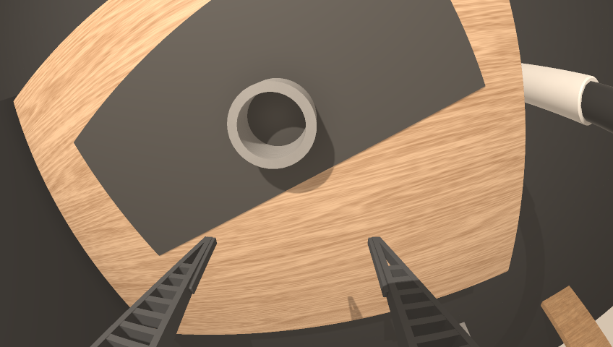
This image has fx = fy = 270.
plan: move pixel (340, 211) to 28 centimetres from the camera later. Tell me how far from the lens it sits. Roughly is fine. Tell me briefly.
38 centimetres, roughly.
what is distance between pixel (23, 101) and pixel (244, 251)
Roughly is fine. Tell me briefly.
I'd say 57 centimetres.
